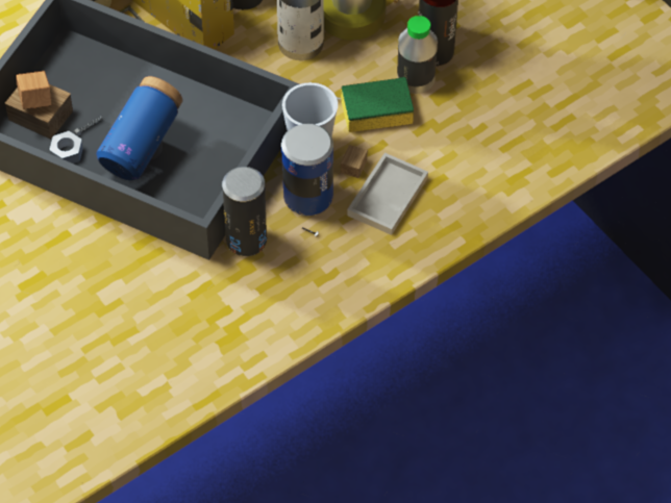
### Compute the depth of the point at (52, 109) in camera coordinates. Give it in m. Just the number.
2.73

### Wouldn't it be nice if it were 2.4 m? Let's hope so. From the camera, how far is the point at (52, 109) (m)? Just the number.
2.73

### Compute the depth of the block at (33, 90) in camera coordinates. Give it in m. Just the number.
2.7

